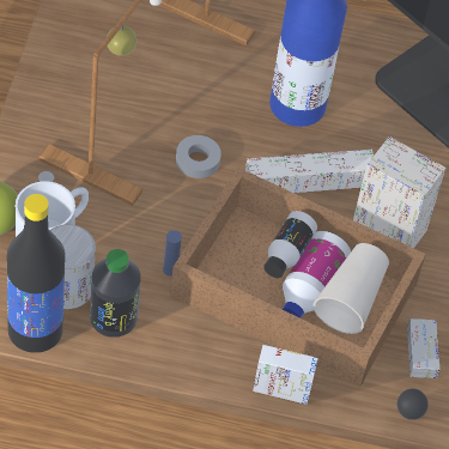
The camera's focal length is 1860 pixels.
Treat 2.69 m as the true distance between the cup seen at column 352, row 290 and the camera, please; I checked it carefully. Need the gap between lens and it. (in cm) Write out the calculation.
Distance = 269.0 cm (given)
There's nothing to calculate: the depth is 269.0 cm.
